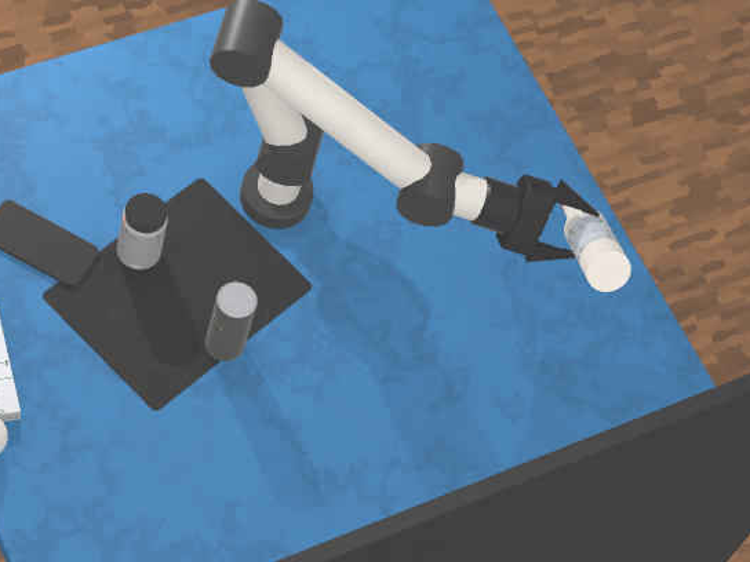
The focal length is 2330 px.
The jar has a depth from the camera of 10.1 feet.
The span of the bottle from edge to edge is 0.2 feet.
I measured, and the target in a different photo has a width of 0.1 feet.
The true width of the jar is 0.2 feet.
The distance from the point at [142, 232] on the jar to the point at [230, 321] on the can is 0.6 feet.
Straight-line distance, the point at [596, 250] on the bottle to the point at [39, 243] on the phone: 2.5 feet.
